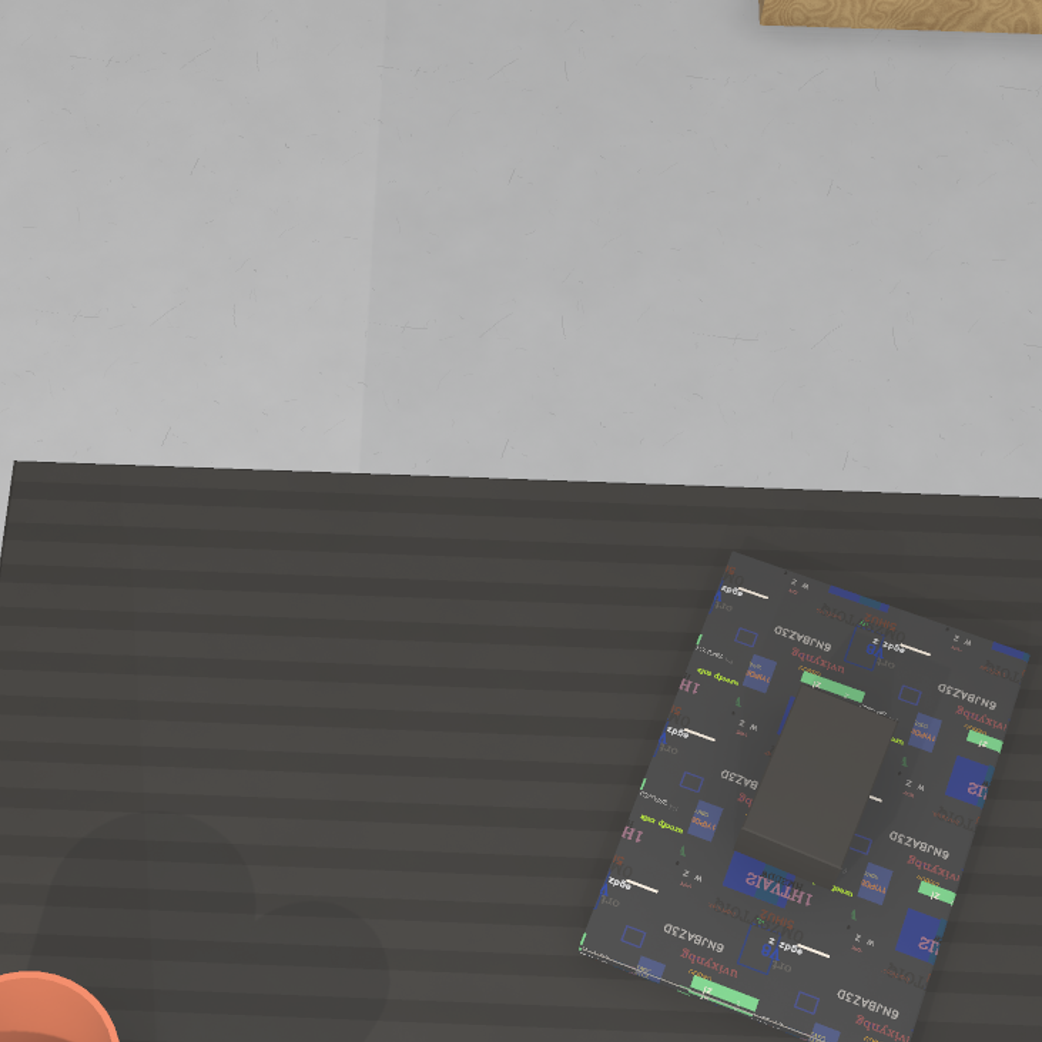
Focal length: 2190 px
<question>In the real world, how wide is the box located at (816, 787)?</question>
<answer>Approximately 49 millimetres.</answer>
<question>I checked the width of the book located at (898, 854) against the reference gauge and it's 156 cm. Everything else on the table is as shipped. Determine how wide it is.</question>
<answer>About 156 millimetres, going by the photo. Is 156 cm a typo?</answer>
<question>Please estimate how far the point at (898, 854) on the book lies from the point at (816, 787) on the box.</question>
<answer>About 56 millimetres apart.</answer>
